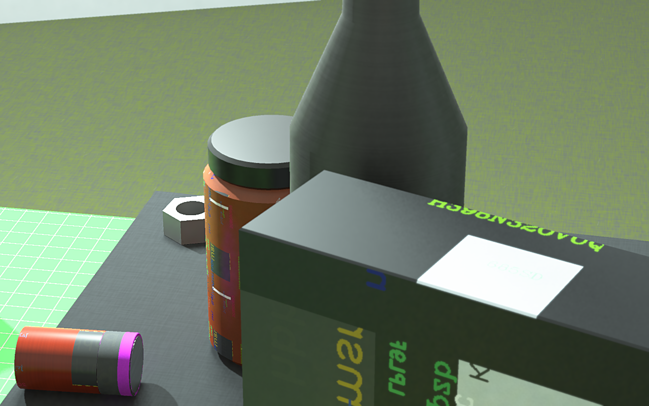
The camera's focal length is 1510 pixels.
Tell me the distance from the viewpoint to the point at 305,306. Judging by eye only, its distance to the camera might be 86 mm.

539 mm.

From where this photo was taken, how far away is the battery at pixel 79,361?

774 mm.

